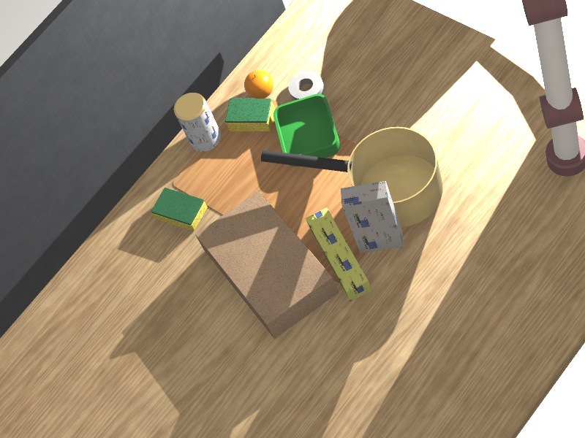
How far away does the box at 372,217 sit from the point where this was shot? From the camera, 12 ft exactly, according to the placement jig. 12 ft
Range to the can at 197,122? 13 ft
